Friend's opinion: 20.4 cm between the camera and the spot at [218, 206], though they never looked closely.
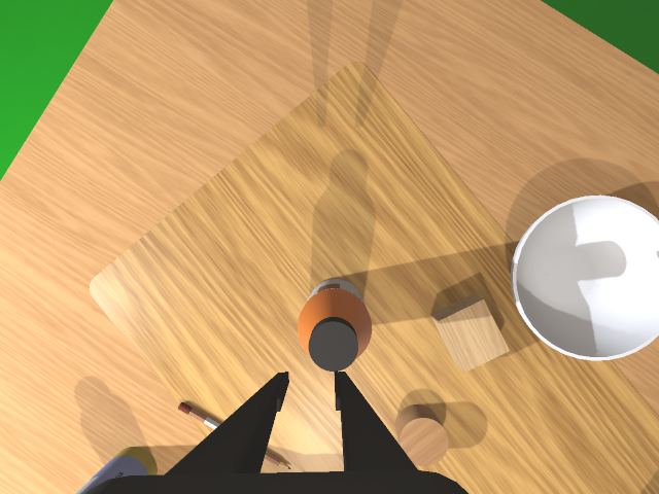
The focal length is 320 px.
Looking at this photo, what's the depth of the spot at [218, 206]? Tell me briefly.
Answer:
33.7 cm.
